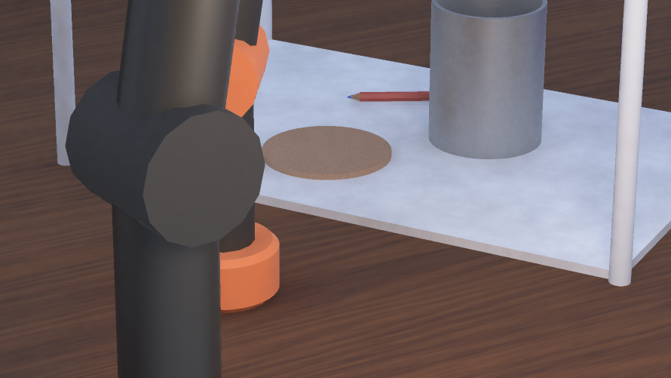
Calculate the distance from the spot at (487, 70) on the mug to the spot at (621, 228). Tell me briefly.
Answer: About 0.21 m, straight-line.
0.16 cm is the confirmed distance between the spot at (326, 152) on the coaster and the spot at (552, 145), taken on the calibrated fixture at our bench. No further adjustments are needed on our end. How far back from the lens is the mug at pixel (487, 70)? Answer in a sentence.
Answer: That's 1.57 m.
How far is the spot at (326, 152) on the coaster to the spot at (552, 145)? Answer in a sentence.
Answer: Roughly 0.16 m. The 0.16 cm figure must have the wrong number or unit.
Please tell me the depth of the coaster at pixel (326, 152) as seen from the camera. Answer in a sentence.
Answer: The camera is 1.6 m from the coaster at pixel (326, 152).
